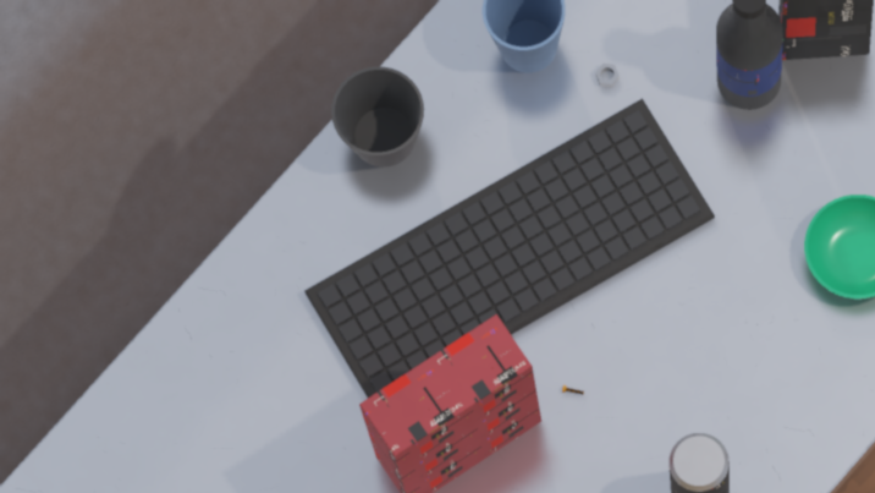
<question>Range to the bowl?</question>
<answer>4.39 meters</answer>
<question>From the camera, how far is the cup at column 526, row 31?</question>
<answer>4.44 meters</answer>
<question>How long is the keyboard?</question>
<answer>0.36 meters</answer>
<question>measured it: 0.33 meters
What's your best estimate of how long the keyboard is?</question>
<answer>0.33 meters</answer>
